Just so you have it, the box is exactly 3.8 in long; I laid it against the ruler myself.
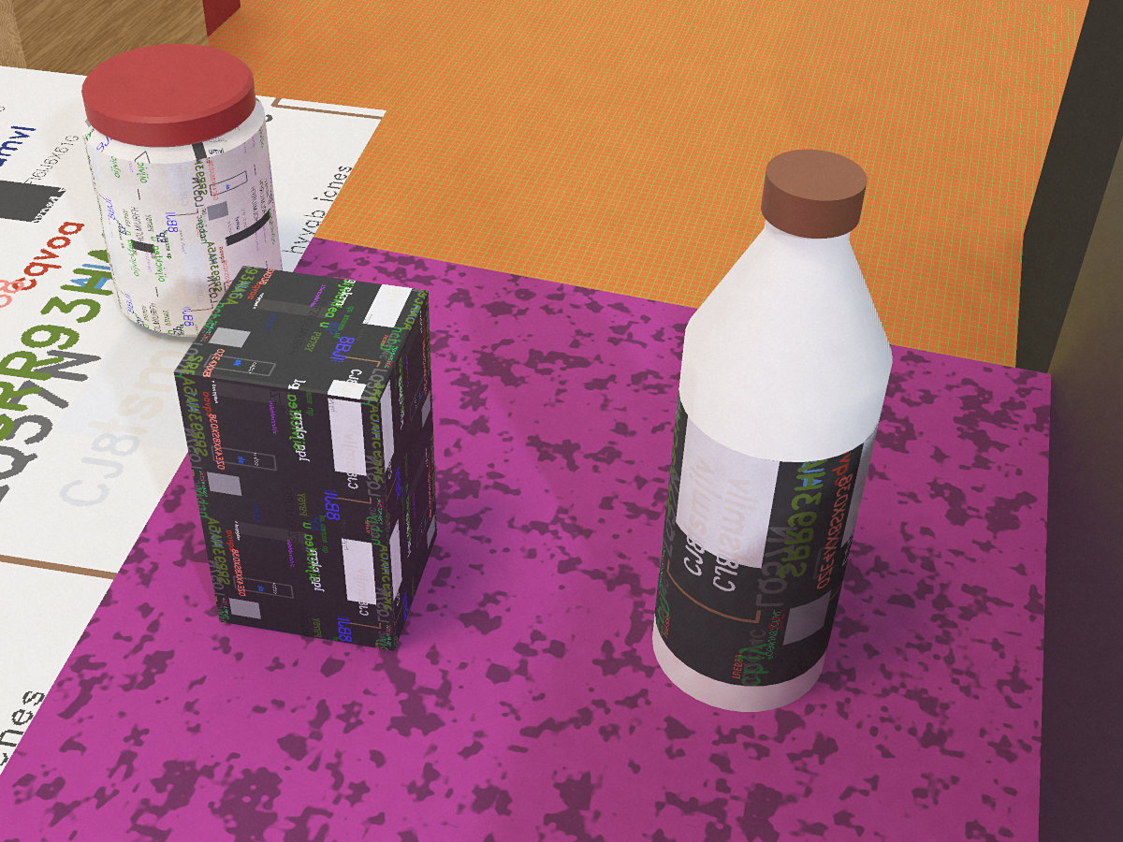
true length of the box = 3.8 in.
